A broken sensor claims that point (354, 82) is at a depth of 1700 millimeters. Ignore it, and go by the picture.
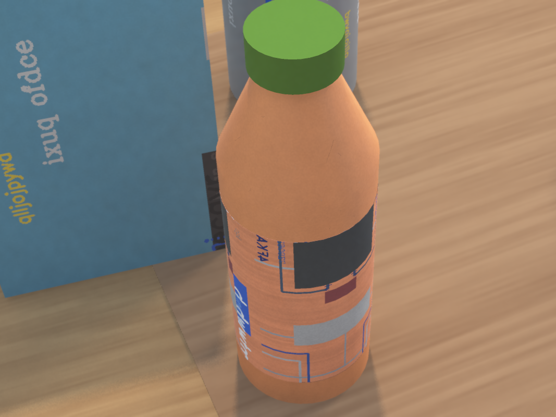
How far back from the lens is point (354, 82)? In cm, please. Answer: Point (354, 82) sits about 51.2 cm away.
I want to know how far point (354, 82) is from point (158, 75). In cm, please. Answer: My estimate is 16.4 cm.
